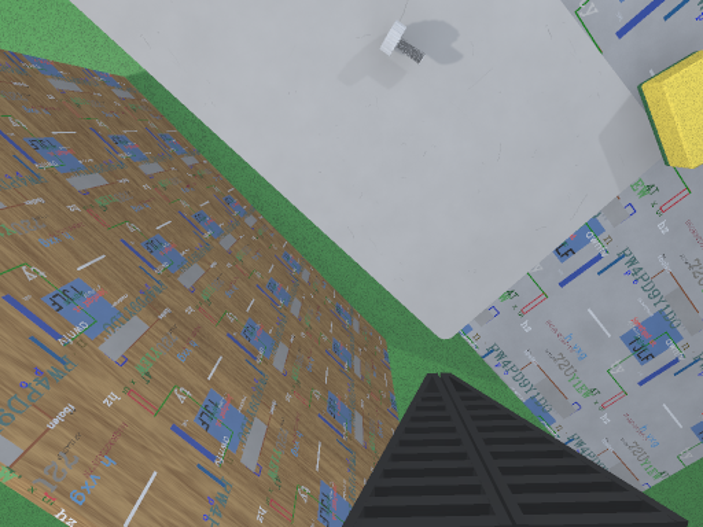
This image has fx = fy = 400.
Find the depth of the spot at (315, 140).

approximately 0.429m

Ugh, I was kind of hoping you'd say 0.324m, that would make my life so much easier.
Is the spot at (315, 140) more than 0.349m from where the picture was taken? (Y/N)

Y

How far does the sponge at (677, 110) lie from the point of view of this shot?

approximately 0.384m

